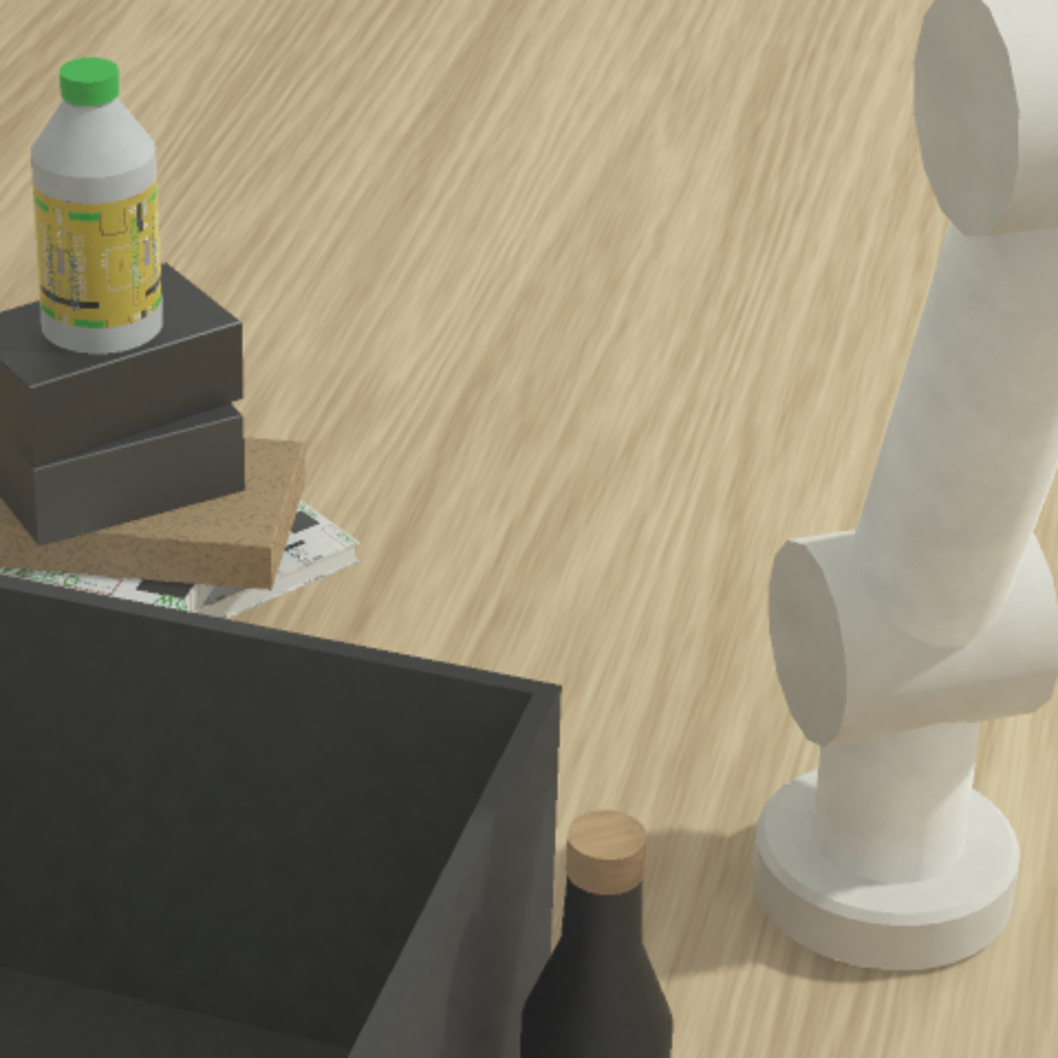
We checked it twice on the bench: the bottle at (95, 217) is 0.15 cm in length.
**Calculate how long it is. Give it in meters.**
Roughly 0.15 metres. The 0.15 cm figure must have the wrong number or unit.

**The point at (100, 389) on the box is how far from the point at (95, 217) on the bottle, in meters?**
0.09 metres

